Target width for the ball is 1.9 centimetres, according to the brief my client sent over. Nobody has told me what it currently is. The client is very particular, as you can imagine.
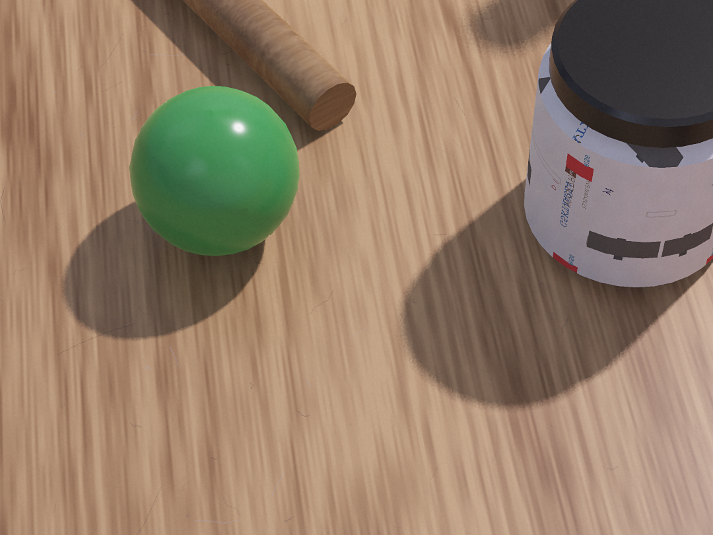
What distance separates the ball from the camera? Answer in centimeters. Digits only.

63.6

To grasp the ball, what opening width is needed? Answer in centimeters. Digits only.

6.5

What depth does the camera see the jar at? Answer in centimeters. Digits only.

60.4

